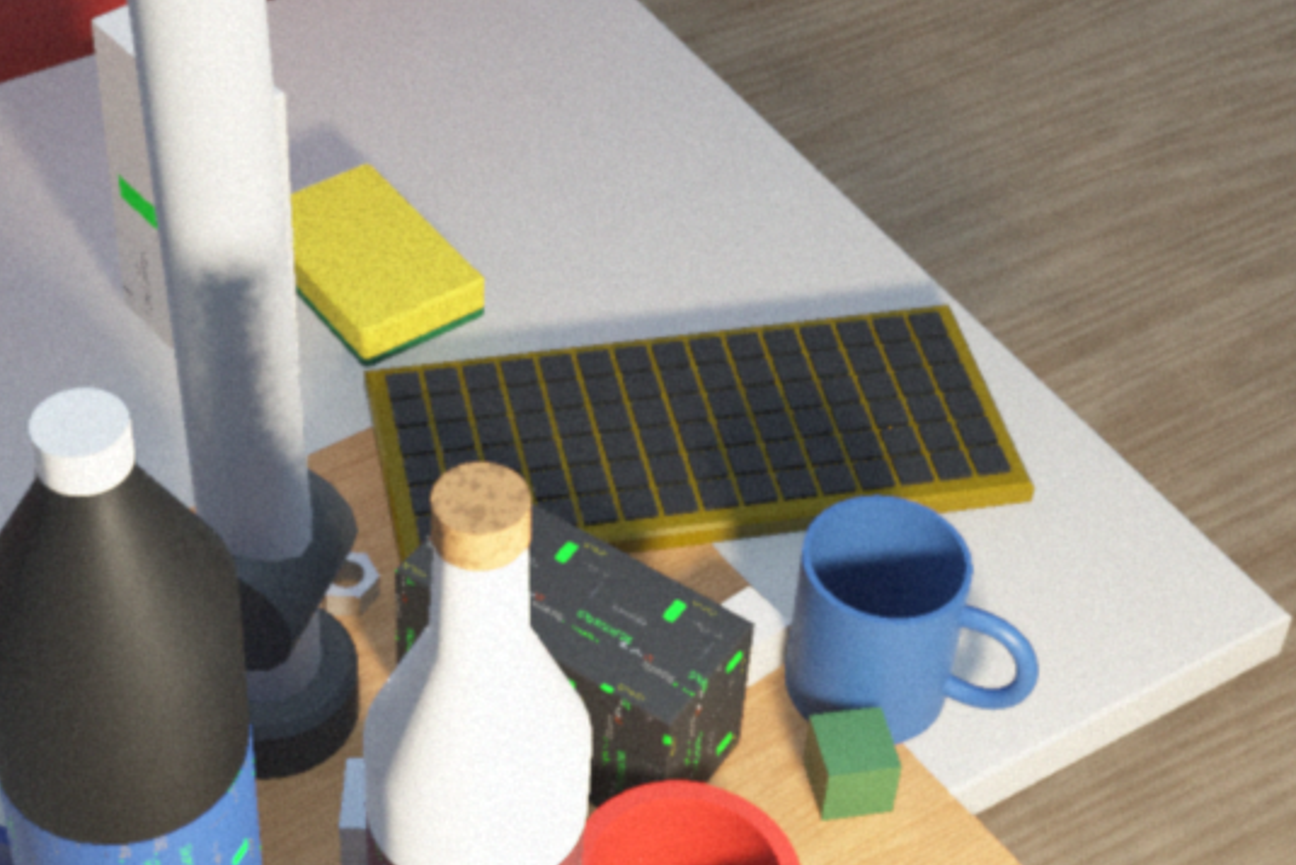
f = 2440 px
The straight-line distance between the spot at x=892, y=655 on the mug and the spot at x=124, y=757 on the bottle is 14 in.
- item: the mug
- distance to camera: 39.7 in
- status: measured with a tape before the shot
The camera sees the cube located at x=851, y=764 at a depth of 39.5 in.
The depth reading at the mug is 39.7 in.
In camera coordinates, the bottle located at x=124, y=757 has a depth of 30.9 in.
